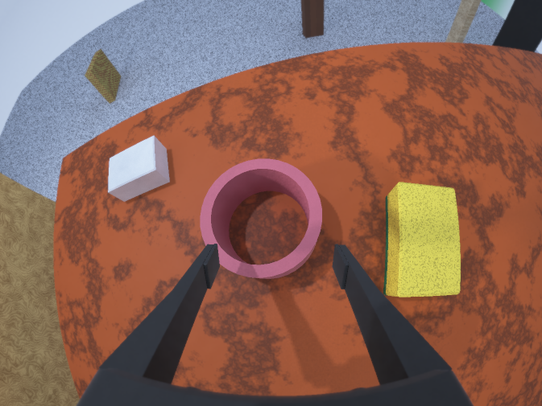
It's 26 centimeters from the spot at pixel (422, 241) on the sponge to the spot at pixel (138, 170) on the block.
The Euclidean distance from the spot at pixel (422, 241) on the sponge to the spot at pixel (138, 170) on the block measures 26 centimeters.
